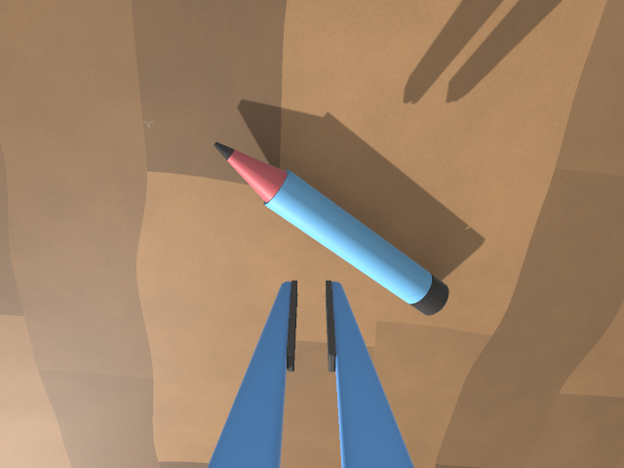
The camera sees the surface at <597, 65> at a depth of 14.1 cm.
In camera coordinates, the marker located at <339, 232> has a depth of 15.2 cm.
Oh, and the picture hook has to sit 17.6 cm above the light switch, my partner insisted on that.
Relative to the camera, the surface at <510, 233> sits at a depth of 16.9 cm.
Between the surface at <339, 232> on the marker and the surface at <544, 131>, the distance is 7.5 cm.
